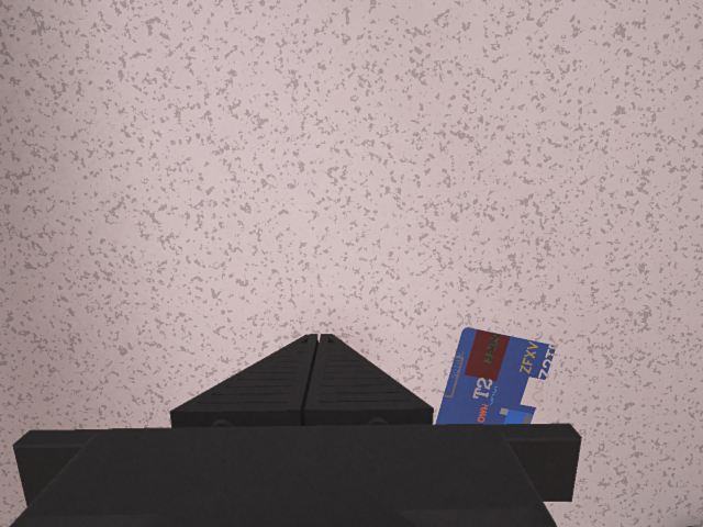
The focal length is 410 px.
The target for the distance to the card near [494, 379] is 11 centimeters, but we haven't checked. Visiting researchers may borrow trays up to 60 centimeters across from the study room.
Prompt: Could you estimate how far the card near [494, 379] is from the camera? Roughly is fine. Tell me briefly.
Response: Estimated at 23 centimeters.

